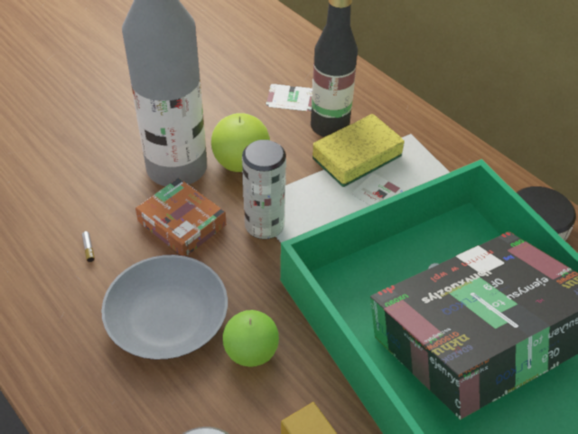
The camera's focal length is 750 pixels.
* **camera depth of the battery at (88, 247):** 96 cm
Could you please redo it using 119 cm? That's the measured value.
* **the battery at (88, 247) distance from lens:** 119 cm
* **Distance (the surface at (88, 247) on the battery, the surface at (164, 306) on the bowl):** 17 cm
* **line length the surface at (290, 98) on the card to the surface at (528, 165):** 71 cm
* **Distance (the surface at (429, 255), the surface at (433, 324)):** 23 cm
